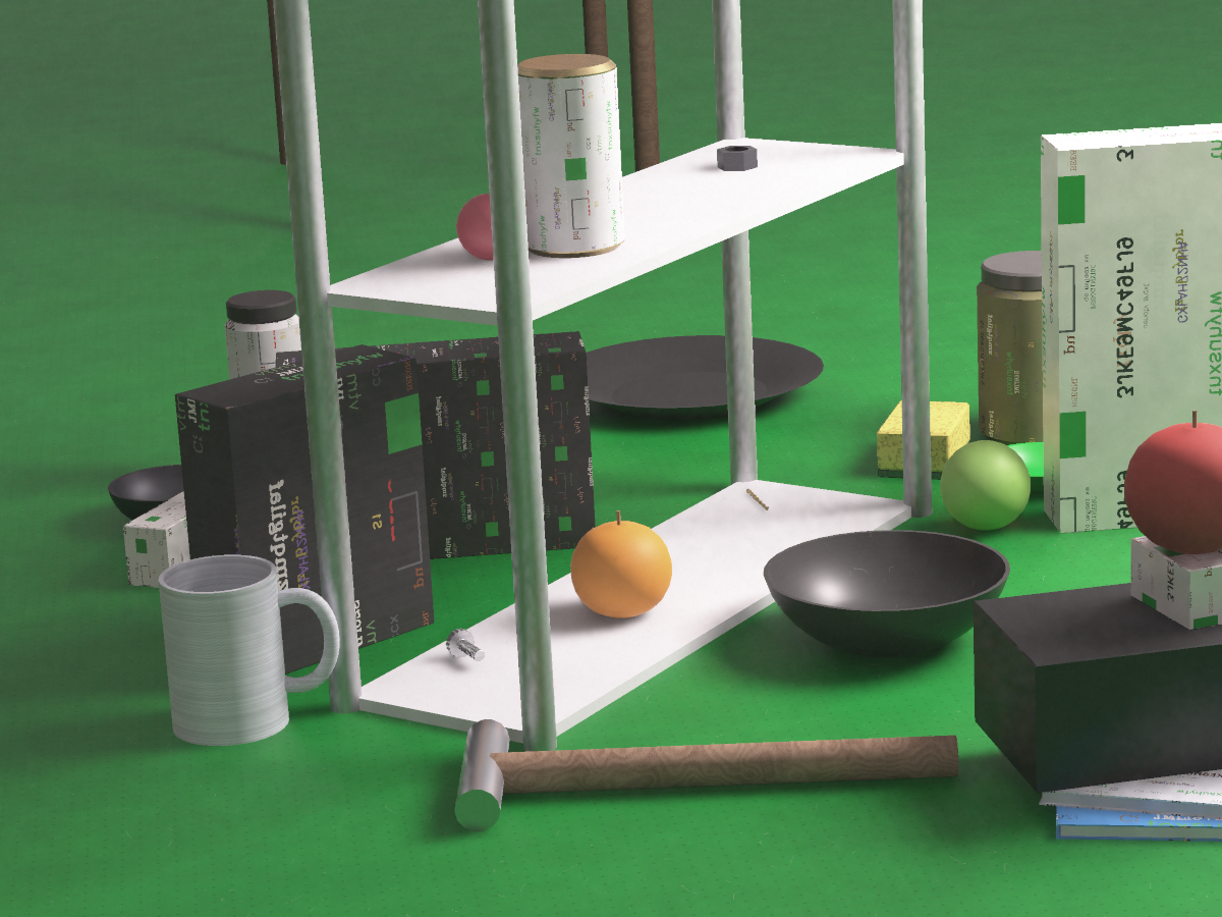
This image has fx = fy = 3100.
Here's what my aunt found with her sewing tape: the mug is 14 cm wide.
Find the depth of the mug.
249 cm
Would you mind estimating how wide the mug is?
14 cm
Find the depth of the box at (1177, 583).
231 cm
